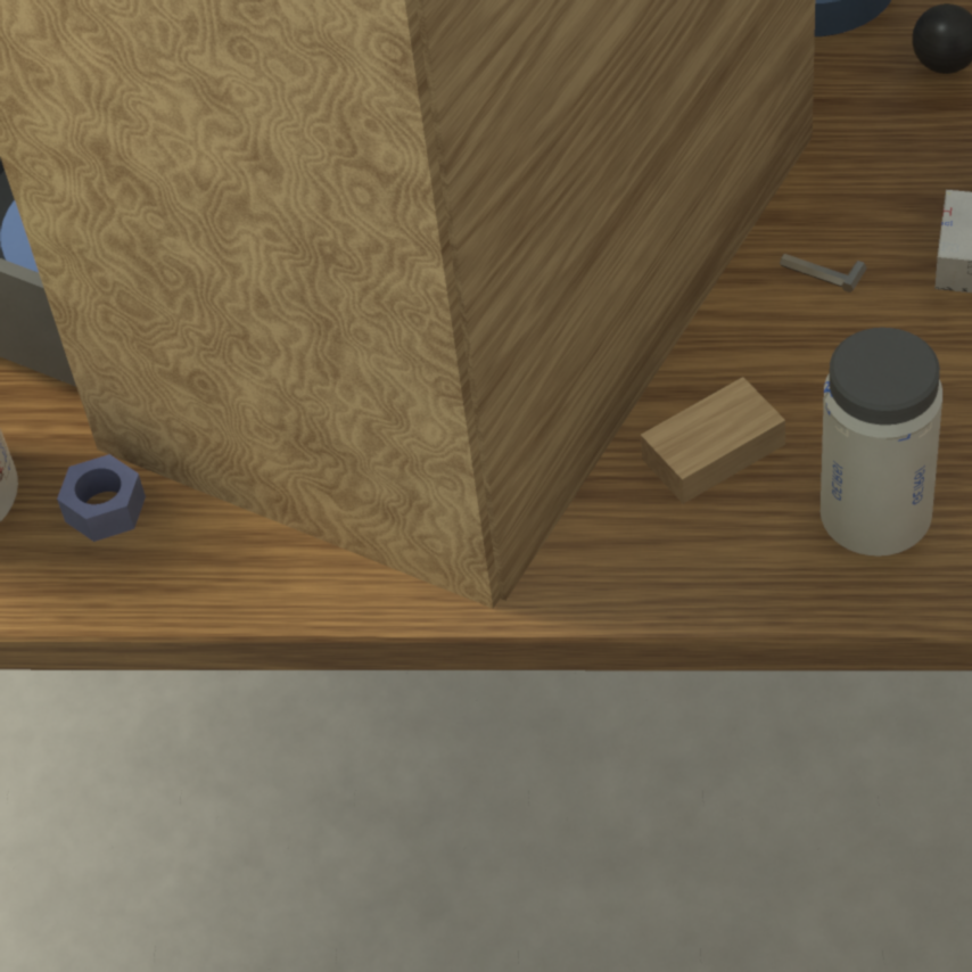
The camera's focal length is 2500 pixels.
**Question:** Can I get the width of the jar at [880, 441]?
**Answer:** approx. 0.06 m

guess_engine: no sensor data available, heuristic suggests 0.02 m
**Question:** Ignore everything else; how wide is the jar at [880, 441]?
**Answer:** approx. 0.06 m

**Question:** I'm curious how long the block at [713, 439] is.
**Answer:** approx. 0.07 m

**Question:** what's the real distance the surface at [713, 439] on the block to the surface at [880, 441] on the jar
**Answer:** approx. 0.13 m

